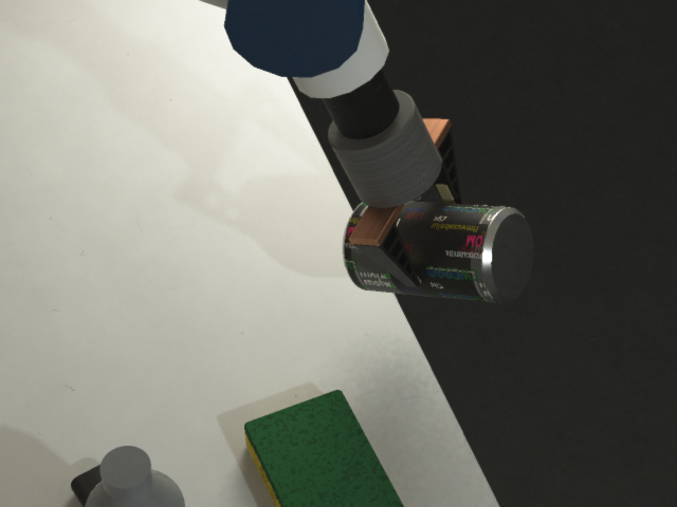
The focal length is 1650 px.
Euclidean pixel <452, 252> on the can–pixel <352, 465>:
15.9 centimeters
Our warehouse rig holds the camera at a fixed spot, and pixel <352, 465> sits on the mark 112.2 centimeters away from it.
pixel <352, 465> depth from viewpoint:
112.2 centimeters
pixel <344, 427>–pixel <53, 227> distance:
31.3 centimeters
